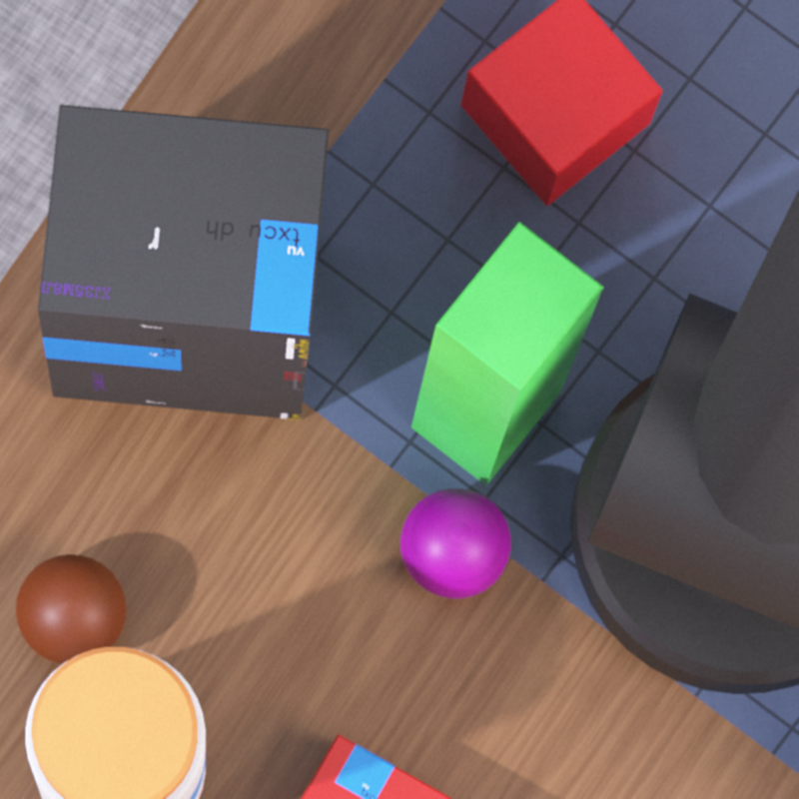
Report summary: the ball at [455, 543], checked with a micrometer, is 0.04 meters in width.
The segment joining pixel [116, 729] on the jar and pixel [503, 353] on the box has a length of 0.19 meters.
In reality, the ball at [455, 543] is 0.04 meters wide.
